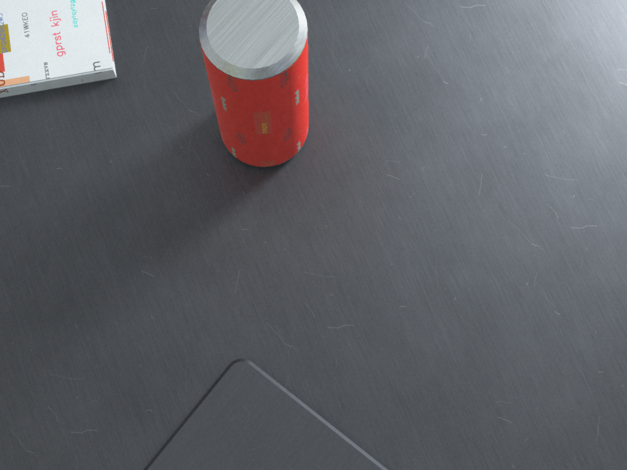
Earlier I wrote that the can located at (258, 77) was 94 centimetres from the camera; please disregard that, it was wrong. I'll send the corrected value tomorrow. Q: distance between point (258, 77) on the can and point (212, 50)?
2.6 centimetres

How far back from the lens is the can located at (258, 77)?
52.1 centimetres

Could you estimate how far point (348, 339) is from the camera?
61.8 centimetres

